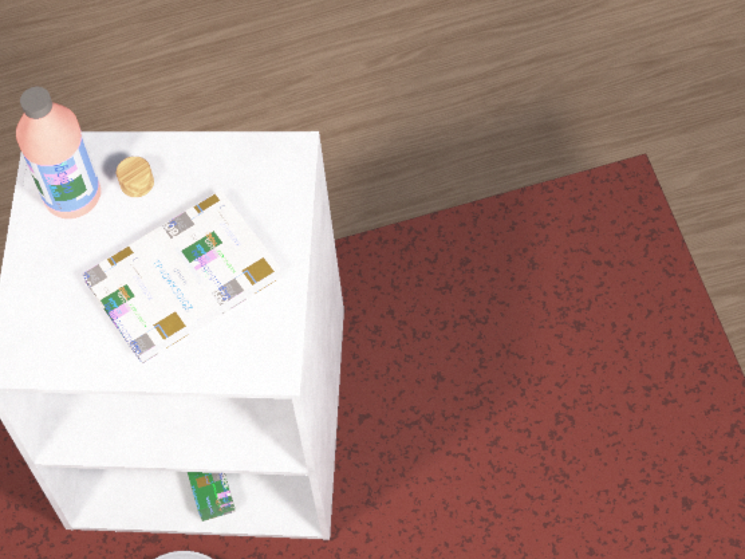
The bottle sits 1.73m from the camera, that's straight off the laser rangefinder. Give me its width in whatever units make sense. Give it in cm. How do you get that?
Depth: about 173.0 cm (from the question)
Opposite edges: (26, 163), (84, 141)
Span in the image = sqrt((84 - 26)^2 + (163 - 141)^2) = 62 px
Focal length: about 1700 px
Real span = depth * span in the image / focal length = 173.0 * 62 / 1700 = 6.3 cm
